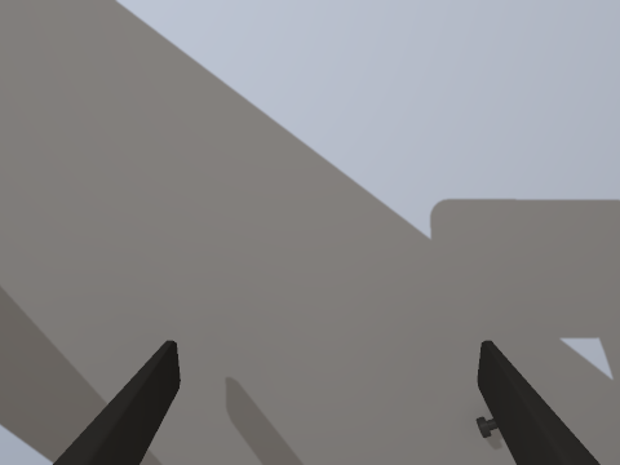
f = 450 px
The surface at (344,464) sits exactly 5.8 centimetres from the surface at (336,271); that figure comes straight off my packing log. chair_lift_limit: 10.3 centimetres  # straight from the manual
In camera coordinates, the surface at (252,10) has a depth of 9.7 centimetres.
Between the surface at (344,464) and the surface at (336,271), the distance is 5.8 centimetres.
